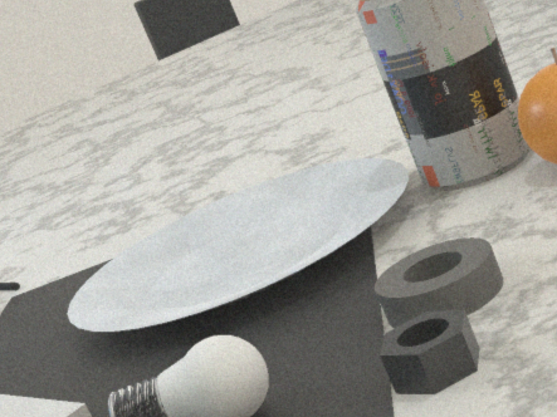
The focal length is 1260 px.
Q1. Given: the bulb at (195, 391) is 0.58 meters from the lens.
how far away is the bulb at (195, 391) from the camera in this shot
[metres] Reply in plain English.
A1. No need to estimate: it's 0.58 meters.

